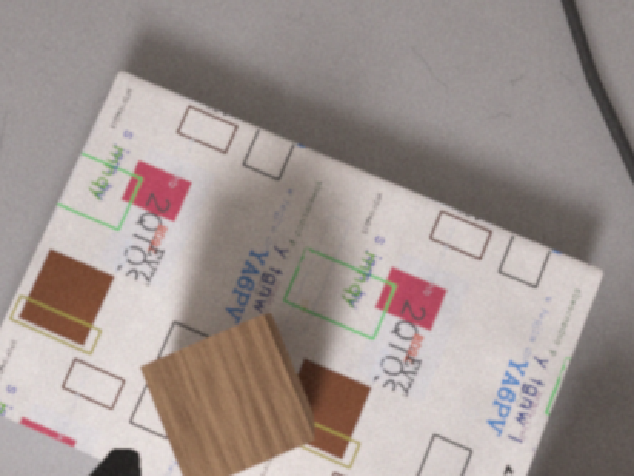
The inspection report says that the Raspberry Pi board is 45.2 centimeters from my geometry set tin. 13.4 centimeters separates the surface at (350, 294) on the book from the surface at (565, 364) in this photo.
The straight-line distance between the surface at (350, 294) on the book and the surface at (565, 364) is 13.4 centimeters.
